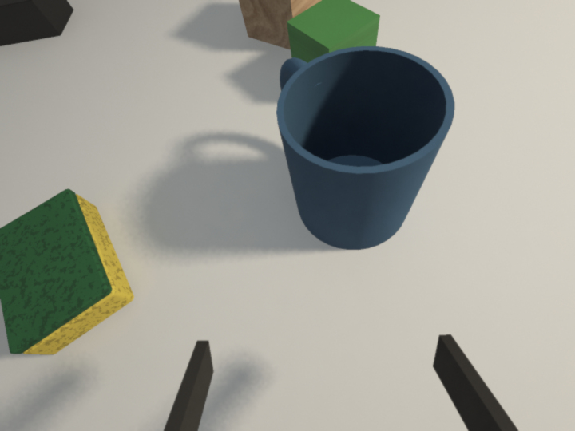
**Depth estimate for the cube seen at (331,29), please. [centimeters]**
20.1 centimetres

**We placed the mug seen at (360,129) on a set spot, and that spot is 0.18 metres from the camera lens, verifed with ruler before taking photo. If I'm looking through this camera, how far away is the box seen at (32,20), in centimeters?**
32.3 centimetres

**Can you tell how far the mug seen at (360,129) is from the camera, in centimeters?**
18 centimetres

